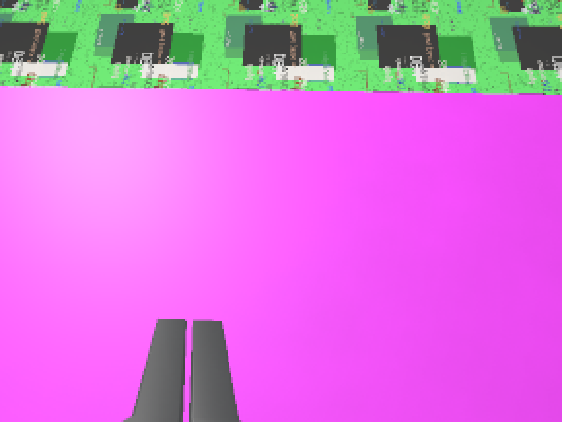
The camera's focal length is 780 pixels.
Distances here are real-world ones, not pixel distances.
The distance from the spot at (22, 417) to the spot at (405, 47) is 153.3cm.
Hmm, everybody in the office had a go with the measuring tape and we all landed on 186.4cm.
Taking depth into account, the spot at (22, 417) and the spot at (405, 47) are 186.4cm apart.
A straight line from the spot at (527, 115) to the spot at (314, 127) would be 15.1cm long.
